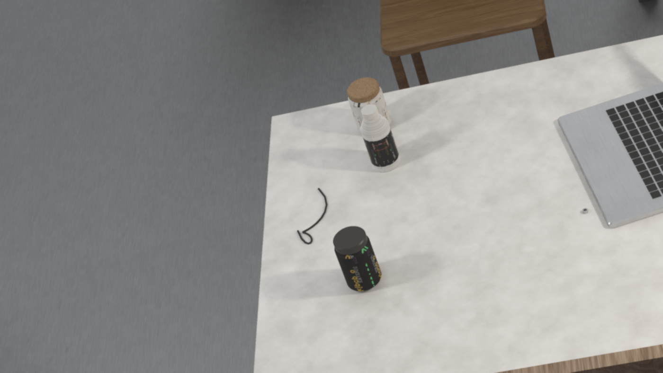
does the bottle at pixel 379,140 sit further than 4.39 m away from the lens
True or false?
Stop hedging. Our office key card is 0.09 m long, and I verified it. false
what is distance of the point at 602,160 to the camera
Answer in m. ~2.7 m
